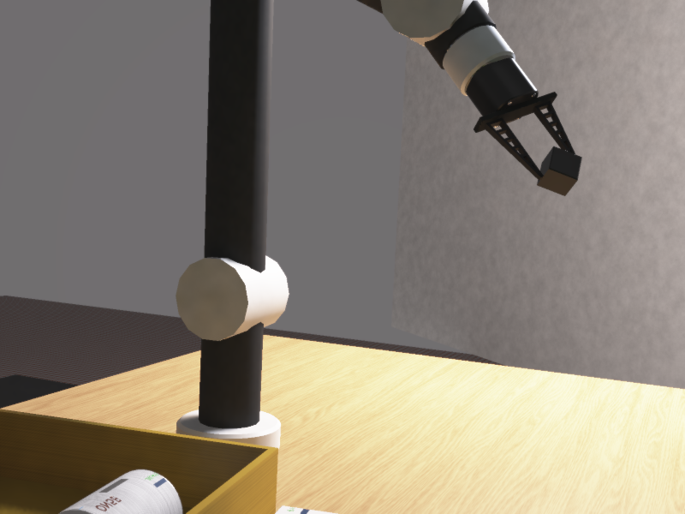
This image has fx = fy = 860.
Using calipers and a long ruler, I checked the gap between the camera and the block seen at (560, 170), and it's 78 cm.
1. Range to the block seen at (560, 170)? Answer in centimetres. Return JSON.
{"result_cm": 78}
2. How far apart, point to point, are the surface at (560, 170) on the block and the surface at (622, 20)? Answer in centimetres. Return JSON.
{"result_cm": 310.8}
